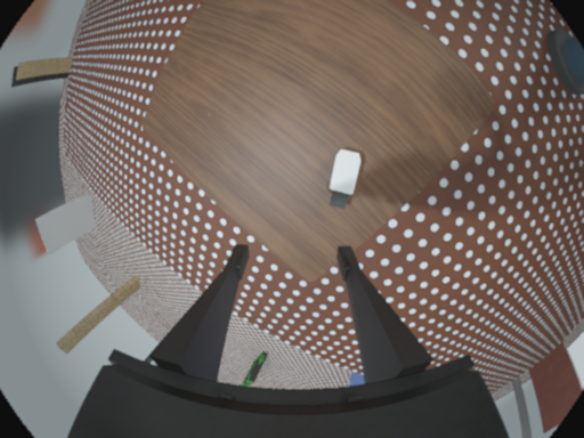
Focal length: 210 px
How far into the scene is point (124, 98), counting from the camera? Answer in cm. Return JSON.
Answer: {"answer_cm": 24.4}
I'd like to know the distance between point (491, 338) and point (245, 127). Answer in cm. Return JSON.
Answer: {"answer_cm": 52.1}
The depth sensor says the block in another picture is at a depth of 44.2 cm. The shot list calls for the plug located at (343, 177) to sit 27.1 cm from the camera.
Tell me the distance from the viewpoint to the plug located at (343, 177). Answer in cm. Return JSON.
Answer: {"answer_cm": 18.7}
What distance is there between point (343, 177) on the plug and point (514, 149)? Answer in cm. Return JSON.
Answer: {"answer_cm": 20.5}
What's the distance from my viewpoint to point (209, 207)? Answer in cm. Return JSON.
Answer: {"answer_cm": 26.9}
